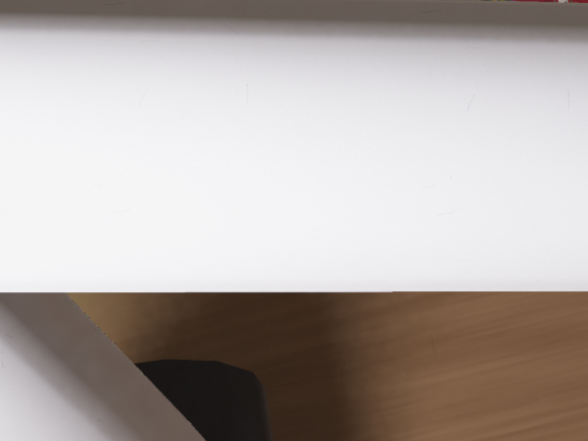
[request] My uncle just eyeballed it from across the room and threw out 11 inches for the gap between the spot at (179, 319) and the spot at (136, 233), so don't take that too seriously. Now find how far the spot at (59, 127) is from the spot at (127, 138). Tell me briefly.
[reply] About 0.7 inches.
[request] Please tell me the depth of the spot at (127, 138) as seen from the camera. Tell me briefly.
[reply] It's 20.4 inches away.
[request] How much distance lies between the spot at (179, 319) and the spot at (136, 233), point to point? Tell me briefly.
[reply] About 21.5 inches.
